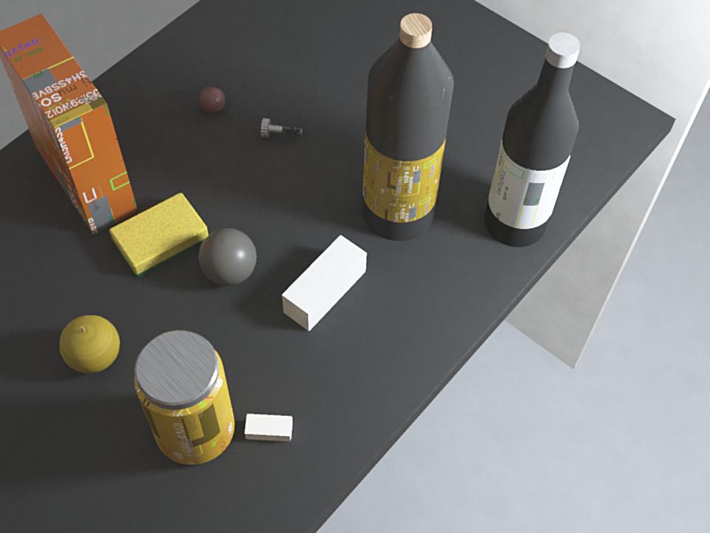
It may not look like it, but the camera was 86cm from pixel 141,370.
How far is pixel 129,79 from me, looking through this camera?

It's 121.9cm away.

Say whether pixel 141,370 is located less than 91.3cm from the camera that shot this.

Yes.

